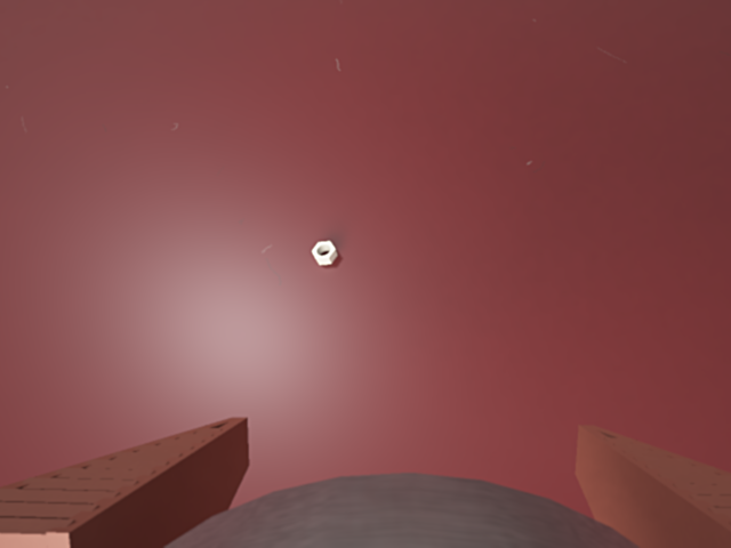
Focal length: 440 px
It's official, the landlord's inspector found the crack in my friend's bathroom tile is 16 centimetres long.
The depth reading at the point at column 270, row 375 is 18.6 centimetres.
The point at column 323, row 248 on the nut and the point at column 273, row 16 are 24.2 centimetres apart.
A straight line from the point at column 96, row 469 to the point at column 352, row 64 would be 28.9 centimetres long.
